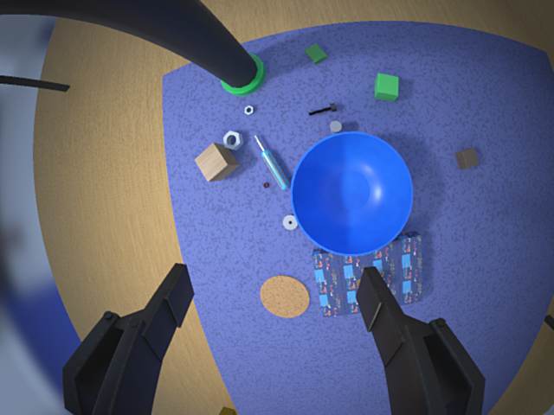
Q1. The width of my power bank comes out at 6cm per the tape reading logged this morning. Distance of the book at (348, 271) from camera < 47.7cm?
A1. Yes.

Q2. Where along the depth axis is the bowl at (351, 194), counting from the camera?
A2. Approximately 37.2cm.

